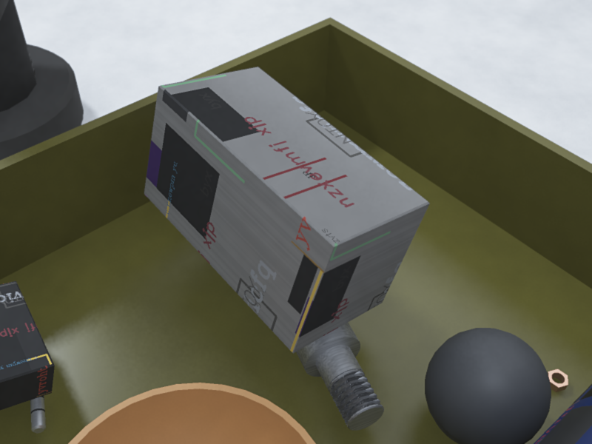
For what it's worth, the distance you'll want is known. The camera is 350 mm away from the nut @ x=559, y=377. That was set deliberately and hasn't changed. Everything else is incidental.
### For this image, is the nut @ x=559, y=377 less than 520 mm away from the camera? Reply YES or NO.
YES

